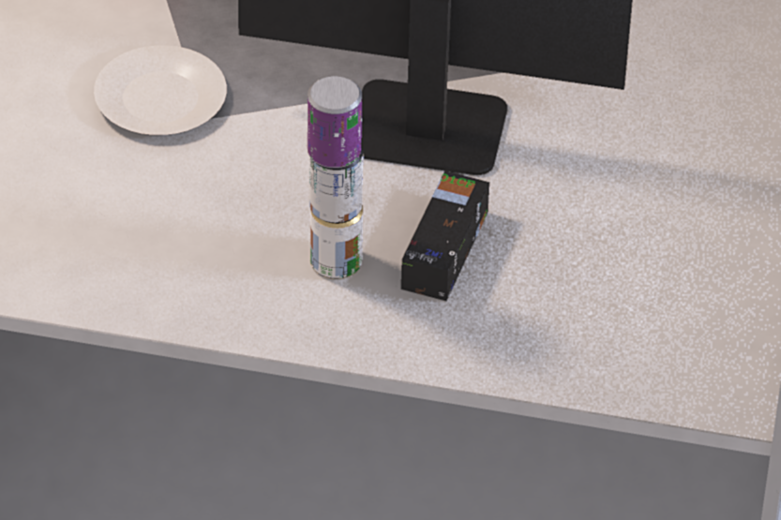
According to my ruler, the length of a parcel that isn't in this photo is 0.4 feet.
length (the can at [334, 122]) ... 0.4 feet.
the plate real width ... 0.6 feet.
